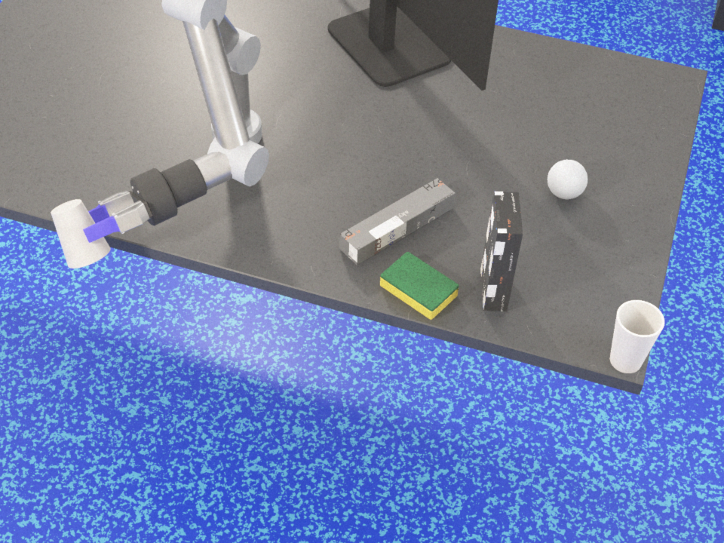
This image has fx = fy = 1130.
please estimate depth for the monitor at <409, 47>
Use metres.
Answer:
approx. 2.17 meters
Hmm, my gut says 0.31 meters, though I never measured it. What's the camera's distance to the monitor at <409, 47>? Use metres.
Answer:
approx. 2.17 meters
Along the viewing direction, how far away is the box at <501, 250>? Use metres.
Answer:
approx. 1.66 meters
